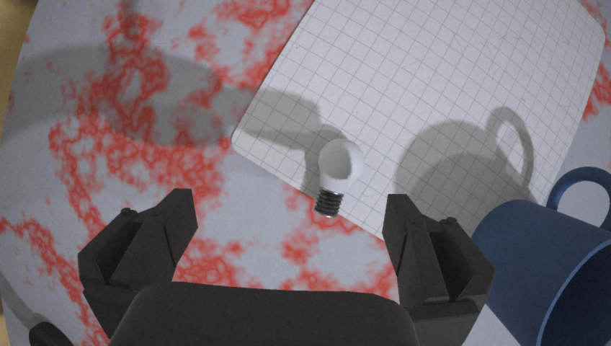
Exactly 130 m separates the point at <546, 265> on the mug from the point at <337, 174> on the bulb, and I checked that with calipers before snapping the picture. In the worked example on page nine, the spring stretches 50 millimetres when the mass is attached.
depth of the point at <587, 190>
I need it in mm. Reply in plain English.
Depth: 200 millimetres.
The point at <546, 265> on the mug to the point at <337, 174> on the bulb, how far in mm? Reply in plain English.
Roughly 133 millimetres. The 130 m figure must have the wrong number or unit.
